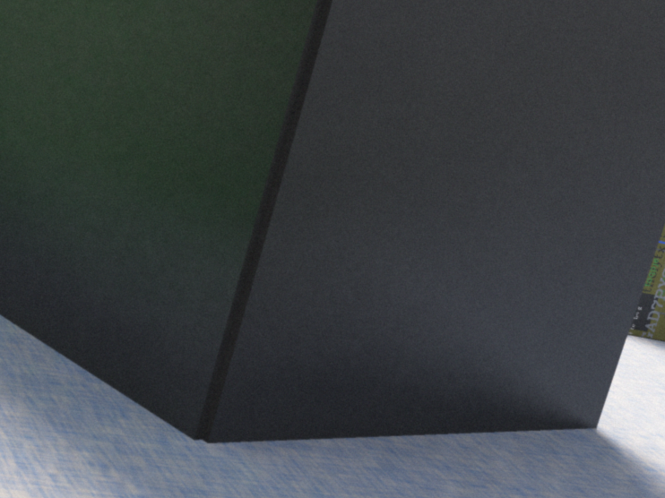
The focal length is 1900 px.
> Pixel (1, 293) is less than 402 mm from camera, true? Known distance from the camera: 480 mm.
no
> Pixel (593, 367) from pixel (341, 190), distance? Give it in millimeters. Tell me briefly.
It comes to 127 mm.
